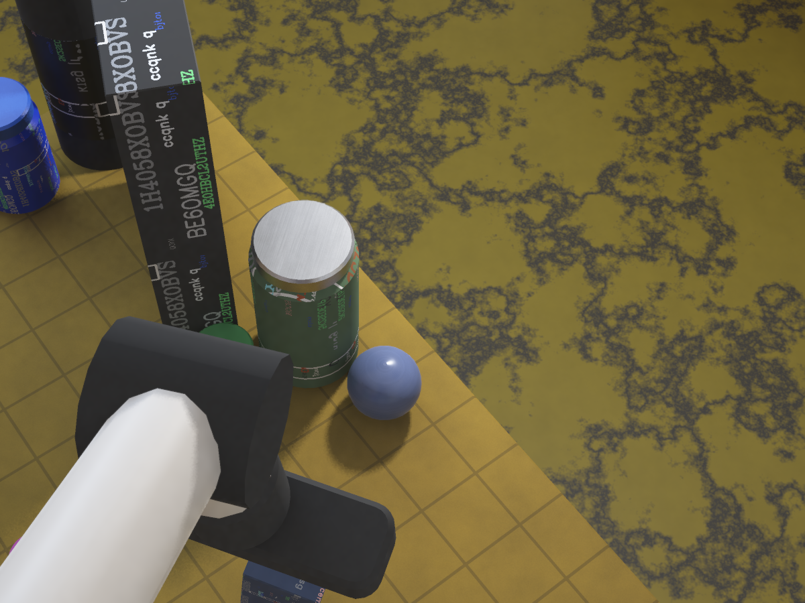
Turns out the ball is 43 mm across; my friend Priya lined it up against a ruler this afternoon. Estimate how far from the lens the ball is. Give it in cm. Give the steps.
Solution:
True size: about 4.3 cm (as stated)
Endpoints: (347, 382), (420, 382)
Apparent size = 420 - 347 = 73 px
Focal length: about 1210 px
Depth = focal length * true size / apparent size = 1210 * 4.3 / 73 = 71.3 cm
